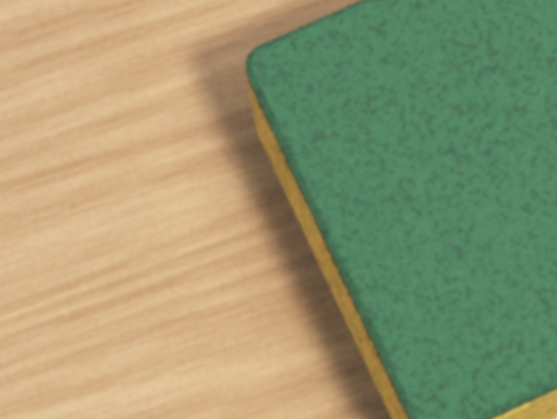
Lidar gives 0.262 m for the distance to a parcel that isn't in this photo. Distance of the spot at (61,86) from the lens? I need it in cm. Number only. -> 46.5
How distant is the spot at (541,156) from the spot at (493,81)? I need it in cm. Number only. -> 1.4
